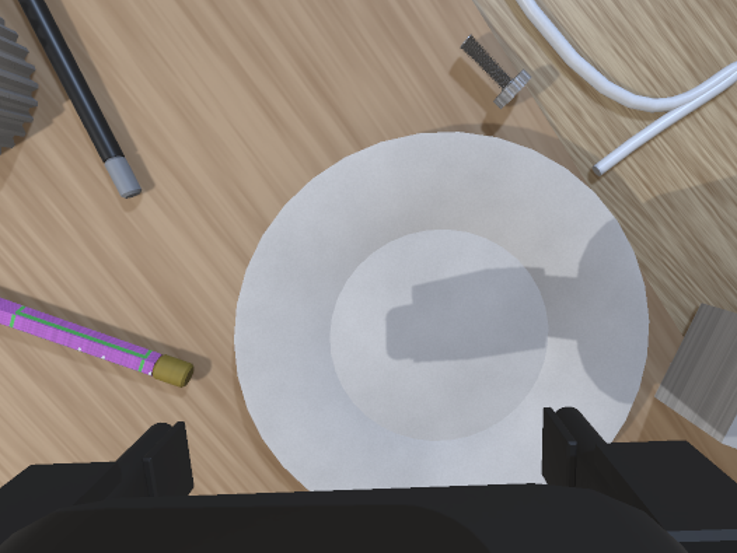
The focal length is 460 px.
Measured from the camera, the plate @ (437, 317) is 0.18 m away.
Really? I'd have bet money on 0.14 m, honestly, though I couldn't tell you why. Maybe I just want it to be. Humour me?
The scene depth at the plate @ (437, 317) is 0.18 m.
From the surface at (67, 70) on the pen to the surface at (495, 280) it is 0.17 m.
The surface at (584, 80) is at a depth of 0.17 m.
